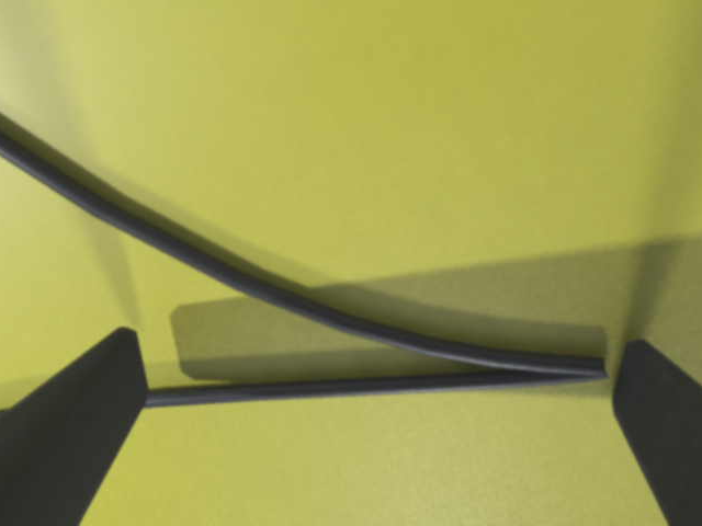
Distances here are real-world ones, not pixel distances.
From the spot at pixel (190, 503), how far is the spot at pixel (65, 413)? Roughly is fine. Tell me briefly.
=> It's about 2 in.
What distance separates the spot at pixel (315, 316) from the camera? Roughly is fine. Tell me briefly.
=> 4 in or so.
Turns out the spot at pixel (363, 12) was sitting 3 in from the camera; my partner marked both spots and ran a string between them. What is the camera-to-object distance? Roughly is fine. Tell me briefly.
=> 3 in from the camera.
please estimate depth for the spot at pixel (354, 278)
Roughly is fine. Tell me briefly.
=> Depth: 4 in.
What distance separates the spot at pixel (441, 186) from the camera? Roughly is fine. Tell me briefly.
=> 3 in from the camera.
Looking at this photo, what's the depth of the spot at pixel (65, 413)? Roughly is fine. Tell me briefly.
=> 3 in from the camera.
